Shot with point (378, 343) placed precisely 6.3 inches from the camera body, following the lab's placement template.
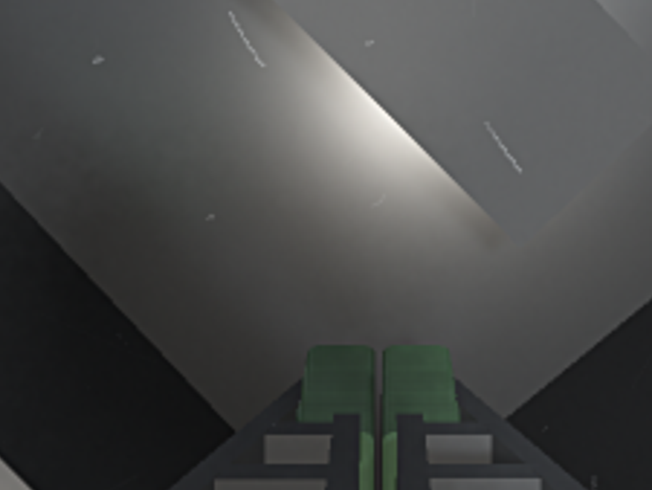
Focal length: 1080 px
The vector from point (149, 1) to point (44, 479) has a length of 2.6 inches.
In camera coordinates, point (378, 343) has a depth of 6.3 inches.
